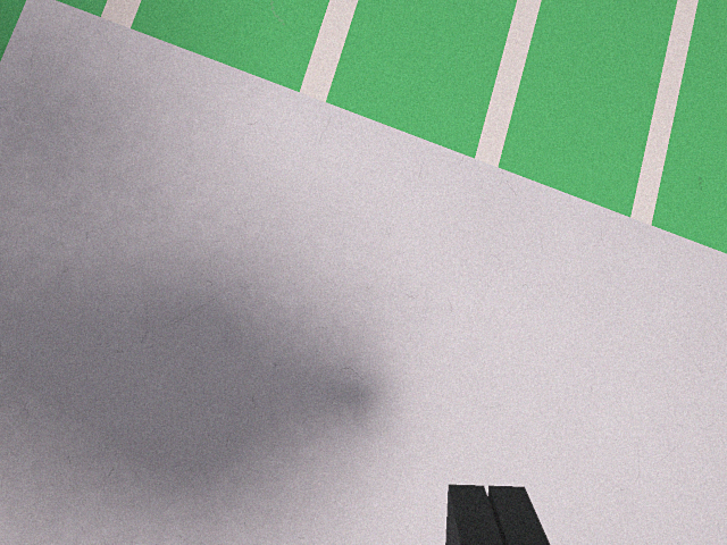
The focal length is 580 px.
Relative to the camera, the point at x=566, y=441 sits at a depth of 17.3cm.
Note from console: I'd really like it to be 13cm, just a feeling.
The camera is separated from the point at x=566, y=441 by 17.3cm.
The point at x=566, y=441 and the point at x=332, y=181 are 10.3cm apart.
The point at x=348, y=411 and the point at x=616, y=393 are 8.4cm apart.
